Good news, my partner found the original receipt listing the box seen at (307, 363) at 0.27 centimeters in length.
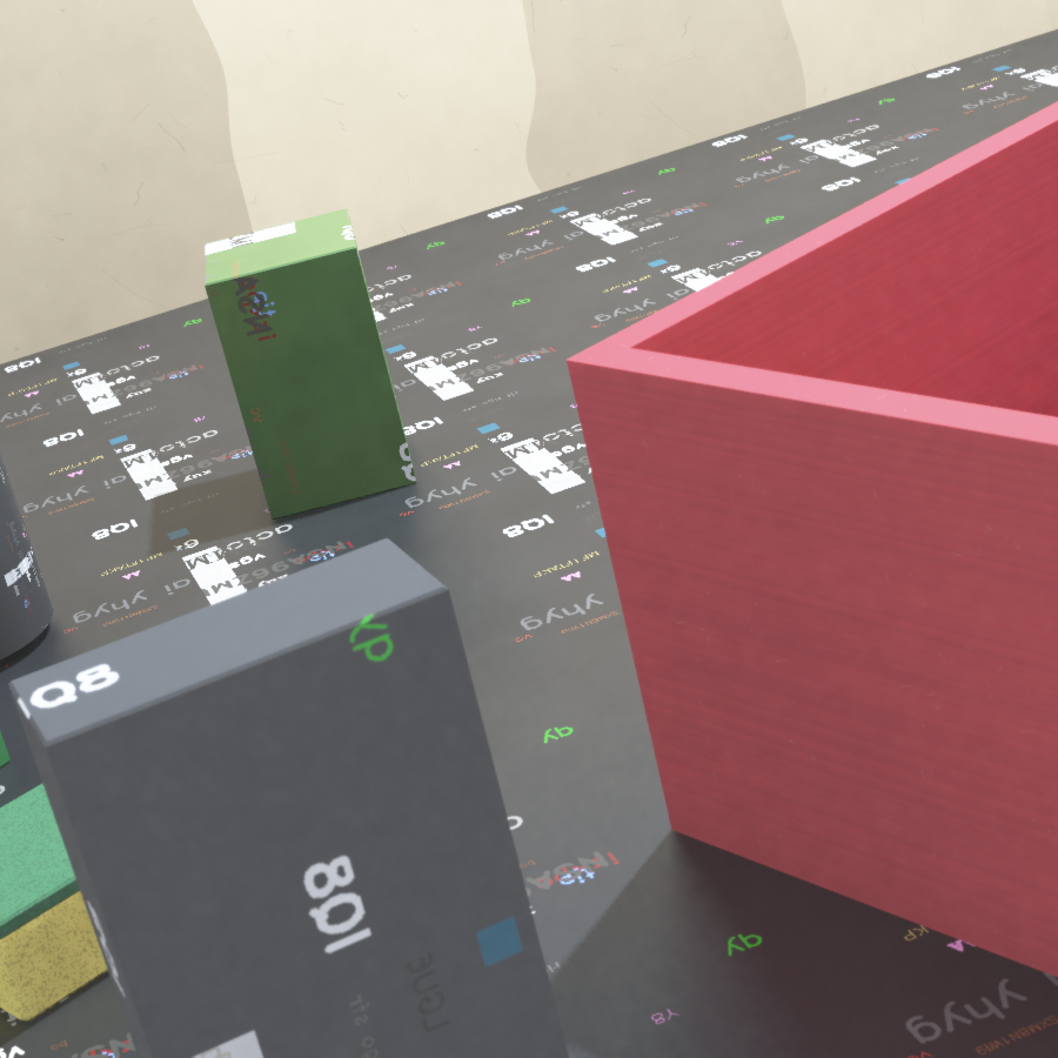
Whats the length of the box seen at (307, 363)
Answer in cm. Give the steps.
0.27 centimeters can't be right, so I'll go by the picture.
Distance from the camera ≈ 109.7 cm
Endpoints: (270, 227), (341, 501)
Span in the image = sqrt((341 - 270)^2 + (501 - 227)^2) = 283 px
Focal length ≈ 2300 px
True span = distance from the camera * span in the image / focal length = 109.7 * 283 / 2300 = 13.5 cm
